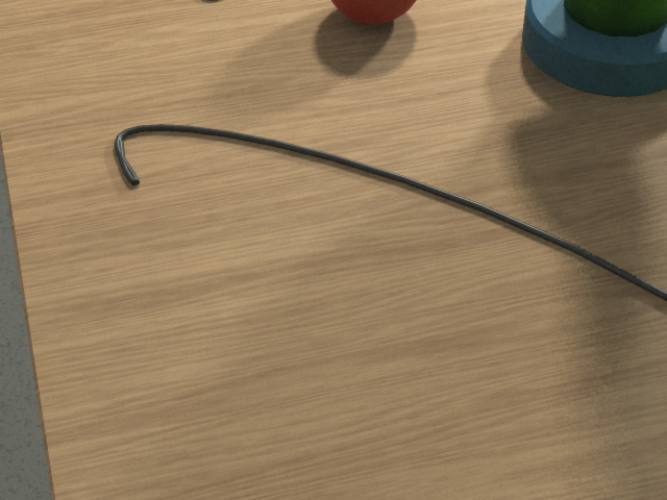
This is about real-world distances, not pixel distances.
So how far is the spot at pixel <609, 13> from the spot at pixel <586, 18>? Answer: 0.7 in
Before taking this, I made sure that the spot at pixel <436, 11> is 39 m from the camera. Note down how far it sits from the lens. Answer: Roughly 39.4 in. The 39 m figure must have the wrong number or unit.
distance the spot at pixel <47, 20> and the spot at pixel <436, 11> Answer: 11.8 in
